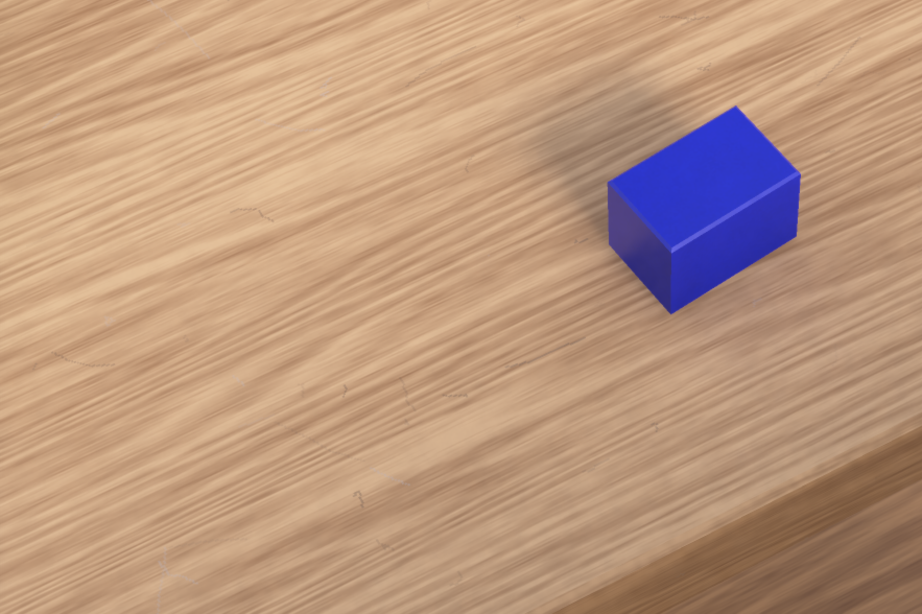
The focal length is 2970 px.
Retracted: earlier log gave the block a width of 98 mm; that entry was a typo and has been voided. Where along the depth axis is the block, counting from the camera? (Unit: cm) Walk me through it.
Actual size ≈ 4.4 cm
Edge pixels: (622, 258), (785, 157)
Size in the image = √((785 - 622)² + (258 - 157)²) = 192 px
Distance from the camera = focal length · actual size / size in the image = 2970 · 4.4 / 192 = 68.1 cm
